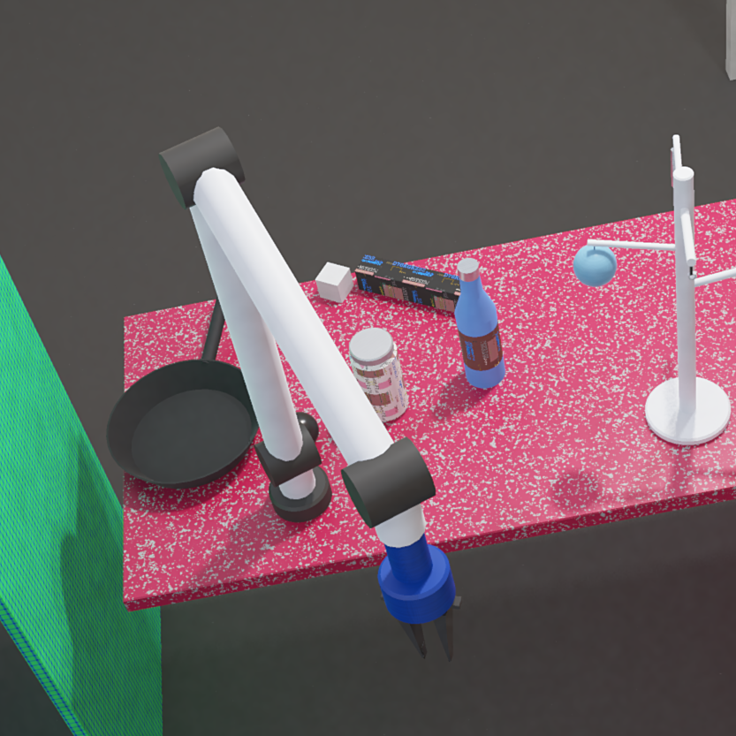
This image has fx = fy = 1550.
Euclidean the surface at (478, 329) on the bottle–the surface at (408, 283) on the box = 24 centimetres.
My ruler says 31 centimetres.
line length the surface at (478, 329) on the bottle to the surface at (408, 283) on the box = 31 centimetres.
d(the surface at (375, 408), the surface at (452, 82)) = 250 centimetres.
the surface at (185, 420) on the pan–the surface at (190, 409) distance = 3 centimetres.
